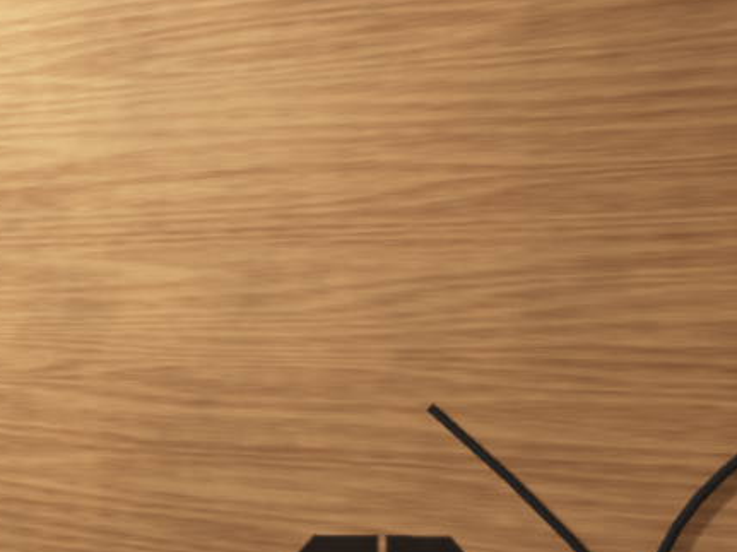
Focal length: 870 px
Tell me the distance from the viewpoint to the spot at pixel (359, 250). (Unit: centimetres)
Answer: about 40.1 centimetres
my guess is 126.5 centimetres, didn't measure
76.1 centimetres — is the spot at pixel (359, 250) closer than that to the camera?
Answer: yes
